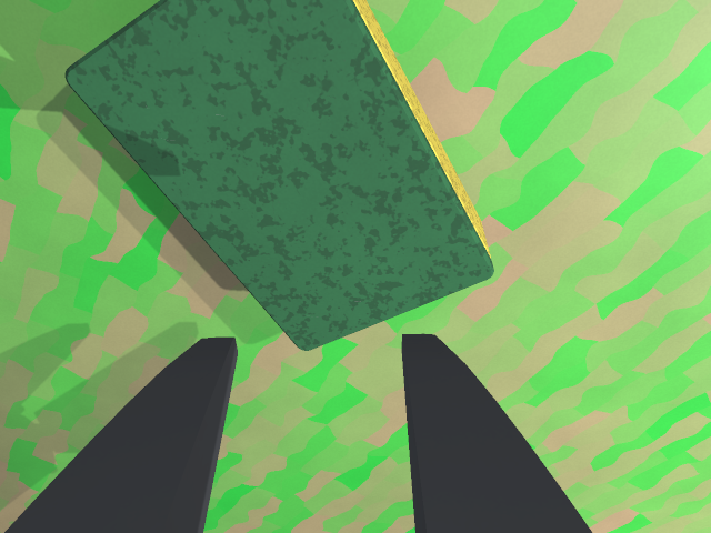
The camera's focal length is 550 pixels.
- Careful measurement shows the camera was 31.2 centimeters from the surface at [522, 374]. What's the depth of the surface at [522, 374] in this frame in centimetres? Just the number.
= 31.2
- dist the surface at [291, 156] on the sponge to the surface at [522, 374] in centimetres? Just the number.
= 19.4
